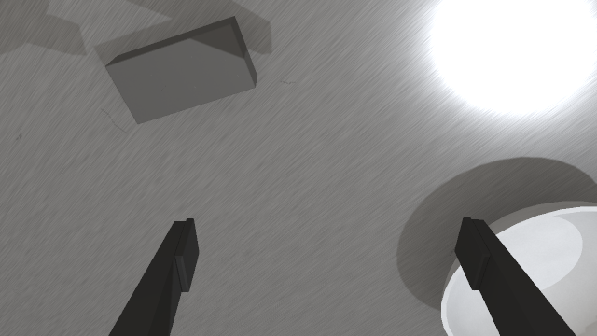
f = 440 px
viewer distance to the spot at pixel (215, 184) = 25 centimetres
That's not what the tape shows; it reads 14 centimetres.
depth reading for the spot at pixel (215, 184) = 14 centimetres
